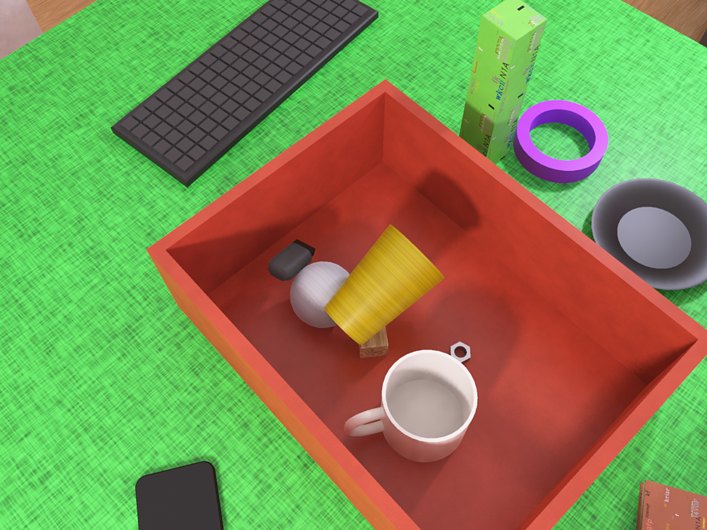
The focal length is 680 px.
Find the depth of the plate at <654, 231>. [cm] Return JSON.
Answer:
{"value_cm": 75.3}
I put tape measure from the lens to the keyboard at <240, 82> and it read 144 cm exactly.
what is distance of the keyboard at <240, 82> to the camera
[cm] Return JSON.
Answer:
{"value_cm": 144}
